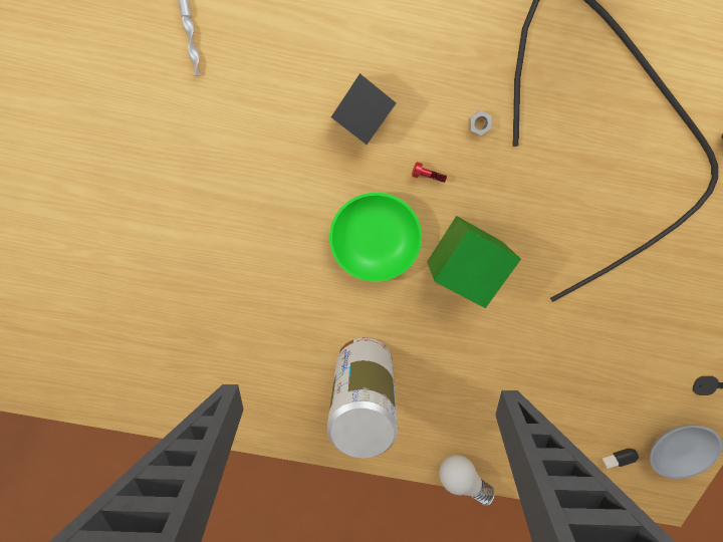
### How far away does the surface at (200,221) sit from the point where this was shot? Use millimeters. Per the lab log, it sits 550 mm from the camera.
550

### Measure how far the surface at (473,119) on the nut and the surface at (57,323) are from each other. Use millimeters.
664

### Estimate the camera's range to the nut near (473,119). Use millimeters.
484

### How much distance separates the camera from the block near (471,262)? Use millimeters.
482

